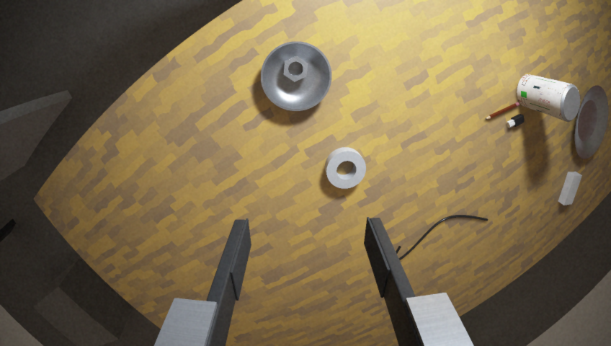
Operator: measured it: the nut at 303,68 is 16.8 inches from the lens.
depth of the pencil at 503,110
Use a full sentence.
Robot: The pencil at 503,110 has a depth from the camera of 19.6 inches.
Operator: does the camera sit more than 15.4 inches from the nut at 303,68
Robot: Yes.
